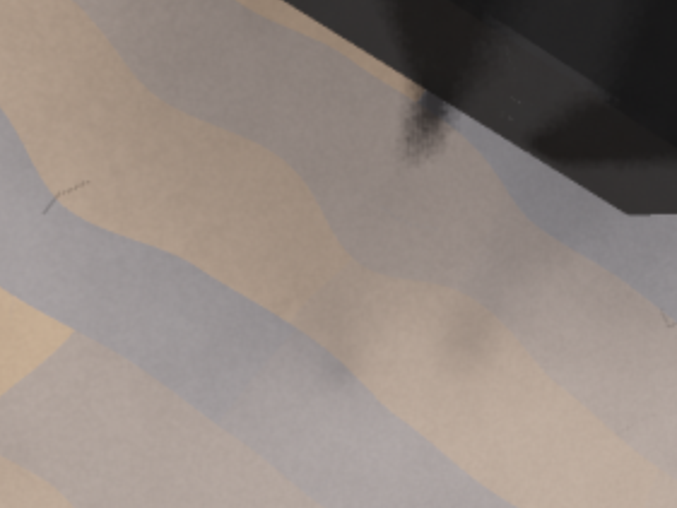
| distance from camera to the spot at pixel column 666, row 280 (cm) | 15 |
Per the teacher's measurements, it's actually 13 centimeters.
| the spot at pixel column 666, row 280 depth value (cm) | 13 |
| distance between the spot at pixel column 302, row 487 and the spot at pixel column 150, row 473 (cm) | 2 |
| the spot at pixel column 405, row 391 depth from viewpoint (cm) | 13 |
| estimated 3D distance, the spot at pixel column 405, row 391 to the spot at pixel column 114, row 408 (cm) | 4 |
